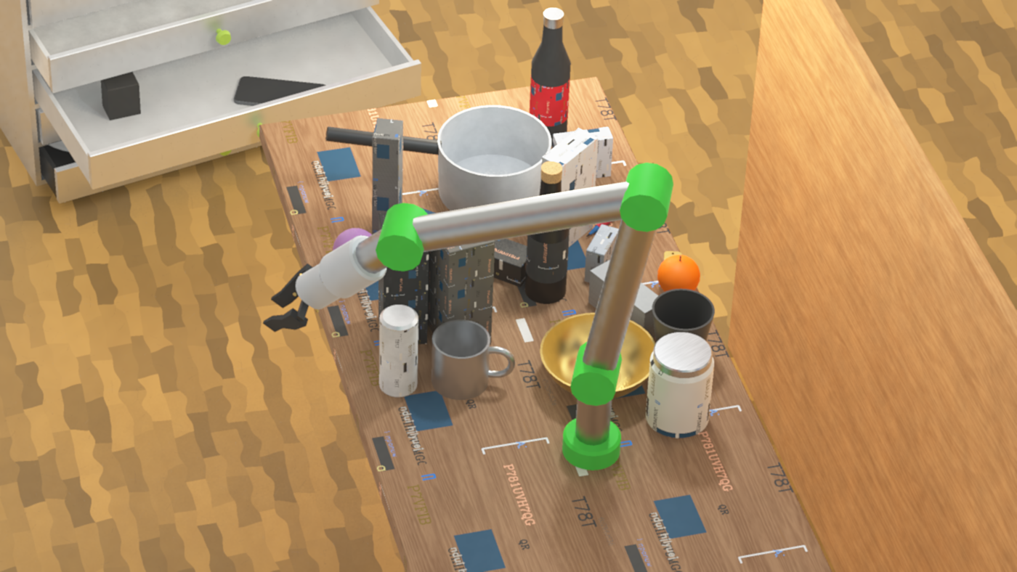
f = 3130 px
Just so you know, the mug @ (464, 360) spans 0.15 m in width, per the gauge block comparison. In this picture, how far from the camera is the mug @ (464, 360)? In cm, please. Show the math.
True size ≈ 15.0 cm (from the question)
Edges: (432, 359), (514, 359)
Apparent size = 514 - 432 = 82 px
Distance = focal length · true size / apparent size = 3130 · 15.0 / 82 = 572.6 cm
